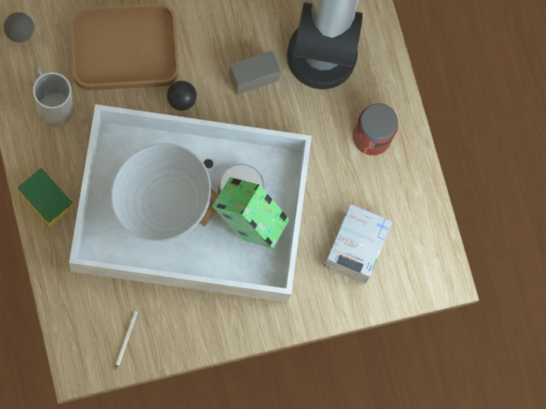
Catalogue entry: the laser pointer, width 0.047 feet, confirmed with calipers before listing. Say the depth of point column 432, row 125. 13.2 feet
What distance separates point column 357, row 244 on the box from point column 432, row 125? 3.5 feet
